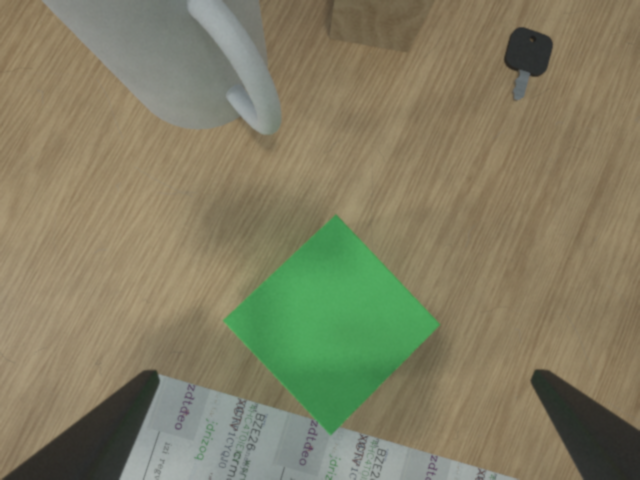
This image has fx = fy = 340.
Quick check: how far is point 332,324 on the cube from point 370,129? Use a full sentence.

Going straight from point 332,324 on the cube to point 370,129 covers 12.3 centimetres.

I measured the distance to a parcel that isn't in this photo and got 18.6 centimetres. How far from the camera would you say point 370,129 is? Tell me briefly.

The range from the camera to point 370,129 is 20.4 centimetres.

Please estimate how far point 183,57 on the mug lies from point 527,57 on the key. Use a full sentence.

A string stretched from point 183,57 on the mug to point 527,57 on the key would measure 19.9 centimetres.

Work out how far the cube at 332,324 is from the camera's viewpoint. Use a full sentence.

Measured from the camera, the cube at 332,324 is 13.5 centimetres away.

